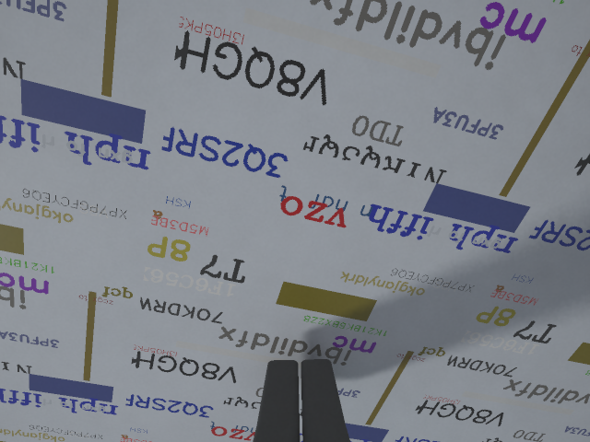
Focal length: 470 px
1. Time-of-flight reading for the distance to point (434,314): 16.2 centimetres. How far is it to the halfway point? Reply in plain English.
That would be 8.1 centimetres.
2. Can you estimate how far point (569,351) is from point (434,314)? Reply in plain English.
Going straight from point (434,314) to point (569,351) covers 5.6 centimetres.
